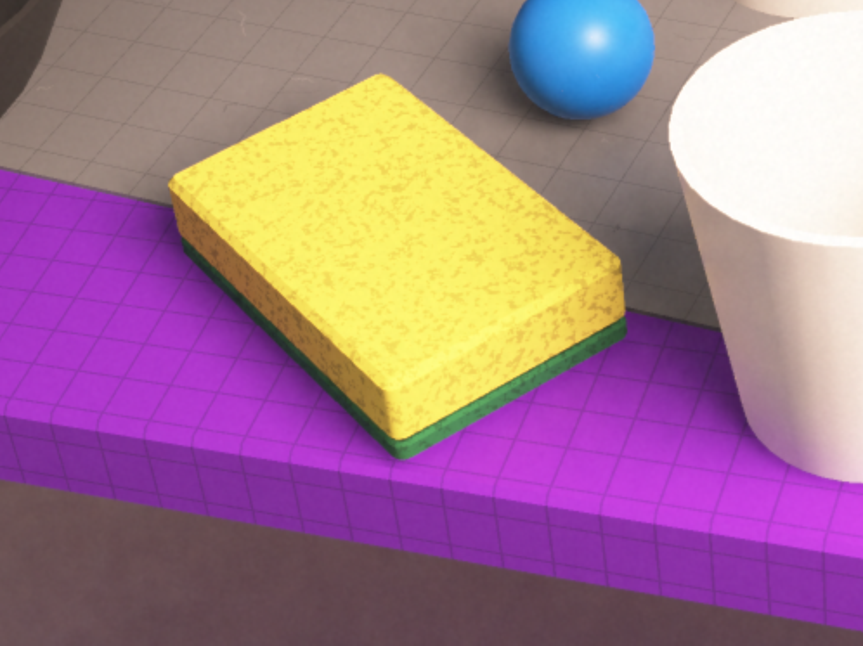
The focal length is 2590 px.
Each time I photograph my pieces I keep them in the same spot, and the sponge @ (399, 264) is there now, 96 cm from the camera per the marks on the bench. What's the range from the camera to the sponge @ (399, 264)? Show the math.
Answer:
Distance = 96.0 cm (from the question)
No estimate is needed, so the answer is 96.0 cm.
